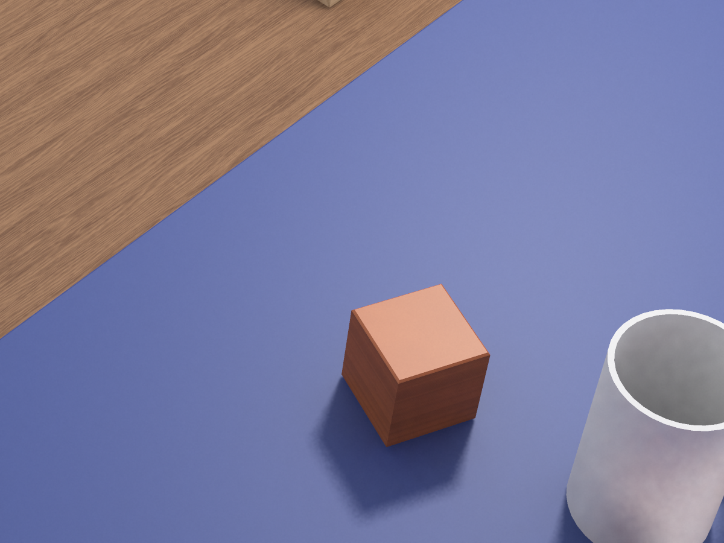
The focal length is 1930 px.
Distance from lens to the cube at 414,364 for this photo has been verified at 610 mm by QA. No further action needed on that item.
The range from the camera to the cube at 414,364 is 610 mm.
